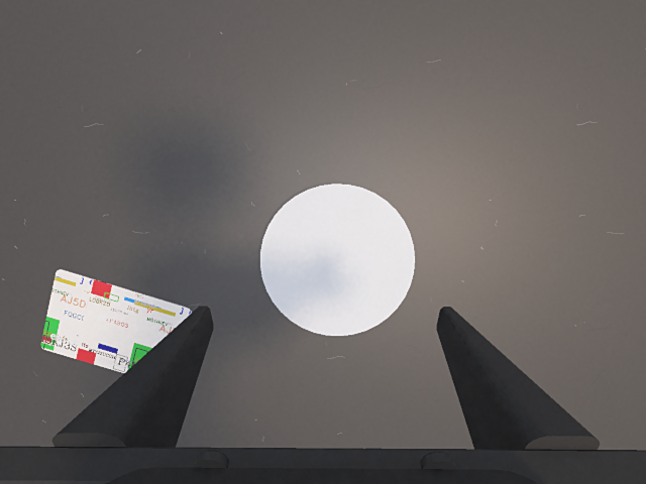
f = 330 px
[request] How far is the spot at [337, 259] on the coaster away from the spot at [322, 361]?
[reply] roughly 6.7 cm
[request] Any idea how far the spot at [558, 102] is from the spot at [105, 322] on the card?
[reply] roughly 29.8 cm
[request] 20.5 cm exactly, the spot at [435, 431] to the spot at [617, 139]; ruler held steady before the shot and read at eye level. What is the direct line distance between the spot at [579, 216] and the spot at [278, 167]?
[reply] roughly 17.9 cm
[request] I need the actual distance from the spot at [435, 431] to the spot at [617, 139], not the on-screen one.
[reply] 20.5 cm
